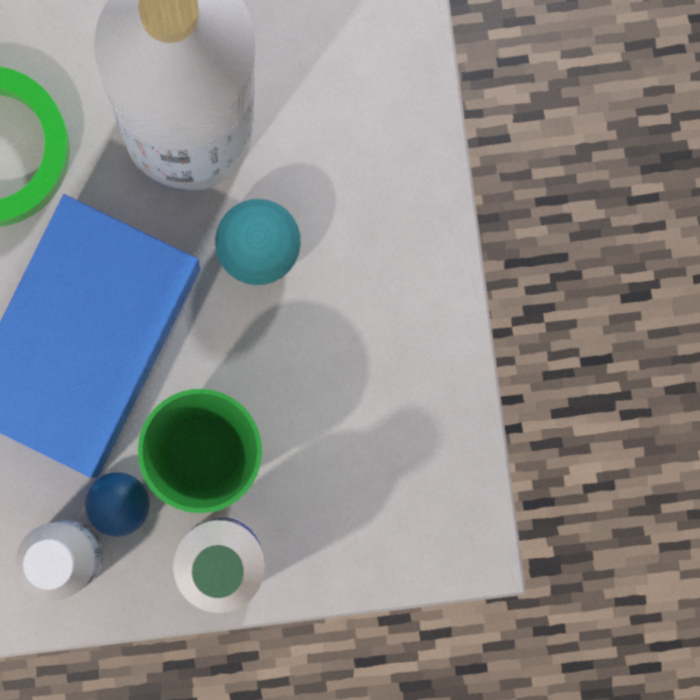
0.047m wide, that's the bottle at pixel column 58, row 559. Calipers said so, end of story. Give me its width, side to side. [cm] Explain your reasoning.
Actual size = 4.7 cm (from the question)
So the width is 4.7 cm.
